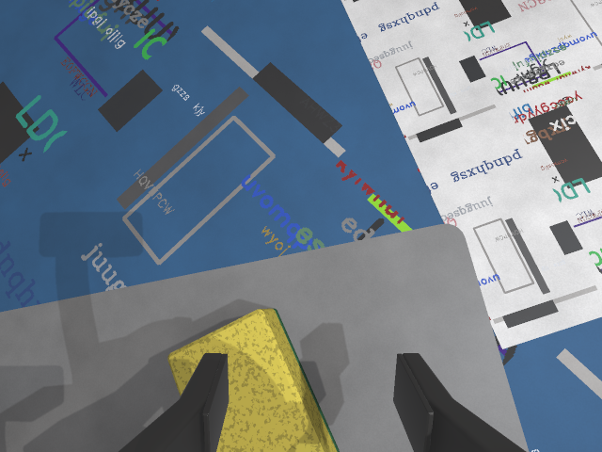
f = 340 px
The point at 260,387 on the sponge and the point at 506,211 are 175 mm apart.
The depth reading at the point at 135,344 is 226 mm.
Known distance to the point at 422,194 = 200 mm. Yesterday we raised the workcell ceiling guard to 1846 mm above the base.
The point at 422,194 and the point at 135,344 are 192 mm apart.
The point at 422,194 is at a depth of 200 mm.
